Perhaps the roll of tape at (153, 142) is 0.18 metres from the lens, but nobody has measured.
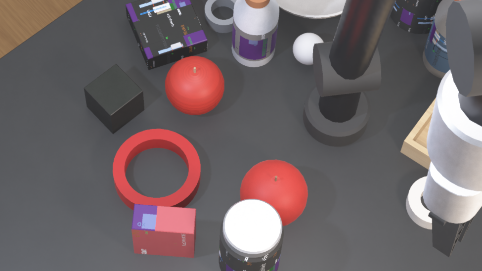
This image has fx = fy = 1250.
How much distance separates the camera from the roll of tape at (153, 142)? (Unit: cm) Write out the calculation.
True span: about 10.2 cm
Opposite edges: (112, 171), (199, 166)
Apparent span = sqrt((199 - 112)^2 + (171 - 166)^2) = 87 px
Distance = focal length * true span / apparent span = 1250 * 10.2 / 87 = 146.6 cm
